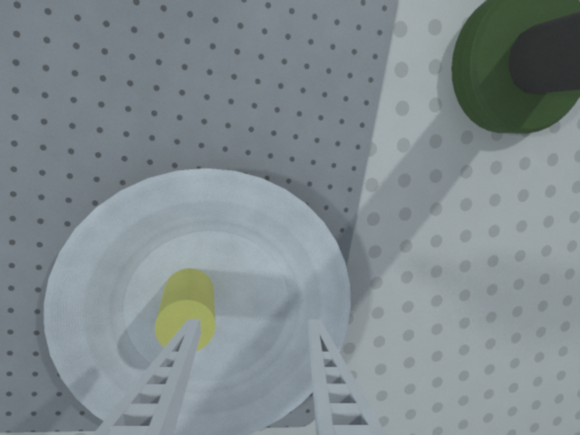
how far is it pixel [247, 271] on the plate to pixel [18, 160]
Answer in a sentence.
It comes to 142 millimetres.
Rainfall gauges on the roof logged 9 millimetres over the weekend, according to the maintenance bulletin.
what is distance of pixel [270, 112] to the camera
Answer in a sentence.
I'd estimate 232 millimetres.
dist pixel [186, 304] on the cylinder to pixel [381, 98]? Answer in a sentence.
My estimate is 171 millimetres.
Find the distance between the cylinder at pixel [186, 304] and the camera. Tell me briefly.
195 millimetres, roughly.
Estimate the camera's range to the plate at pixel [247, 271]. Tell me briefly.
247 millimetres from the camera.
